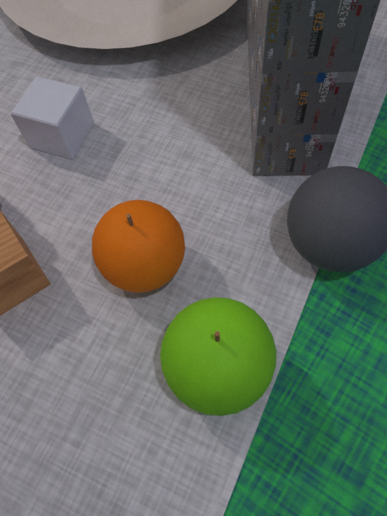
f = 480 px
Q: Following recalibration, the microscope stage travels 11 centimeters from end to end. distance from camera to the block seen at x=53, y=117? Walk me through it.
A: True span: about 5.9 cm
Edges: (16, 106), (91, 127)
Apparent span = sqrt((91 - 16)^2 + (127 - 106)^2) = 78 px
Distance = focal length * true span / apparent span = 480 * 5.9 / 78 = 36.3 cm
